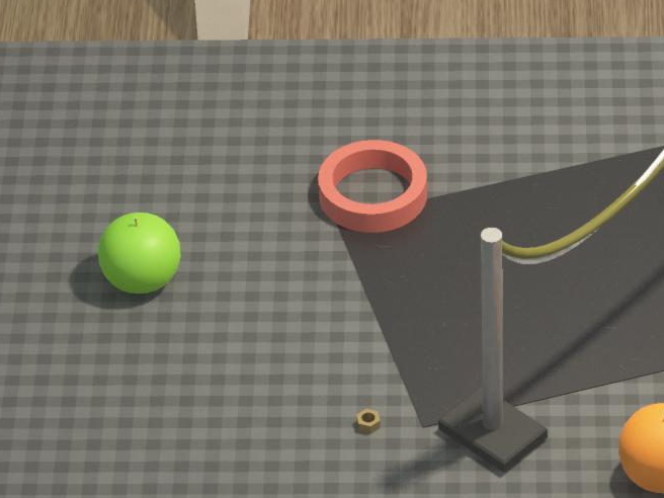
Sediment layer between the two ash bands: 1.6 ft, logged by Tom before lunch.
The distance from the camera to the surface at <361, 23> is 16 ft.
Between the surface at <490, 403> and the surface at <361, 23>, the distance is 5 ft.
